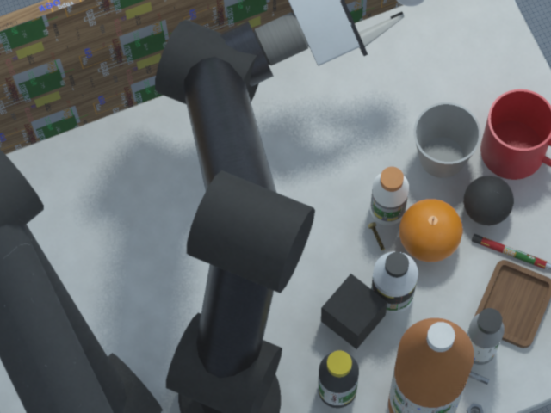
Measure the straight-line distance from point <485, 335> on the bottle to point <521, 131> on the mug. approx 1.1 ft
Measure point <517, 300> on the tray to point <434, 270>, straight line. Close to 0.4 ft.
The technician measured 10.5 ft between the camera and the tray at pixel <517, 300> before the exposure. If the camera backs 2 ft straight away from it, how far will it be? That comes to 12.5 ft.
